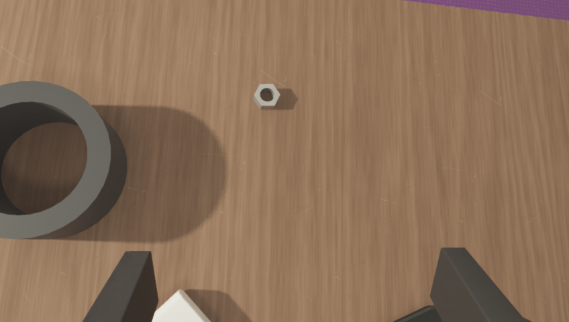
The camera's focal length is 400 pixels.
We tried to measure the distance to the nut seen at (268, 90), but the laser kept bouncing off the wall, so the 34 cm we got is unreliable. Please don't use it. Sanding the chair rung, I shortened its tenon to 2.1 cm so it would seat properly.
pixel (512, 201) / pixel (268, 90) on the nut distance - 24.2 cm.
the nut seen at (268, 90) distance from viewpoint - 33.9 cm.
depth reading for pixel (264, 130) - 33.7 cm.
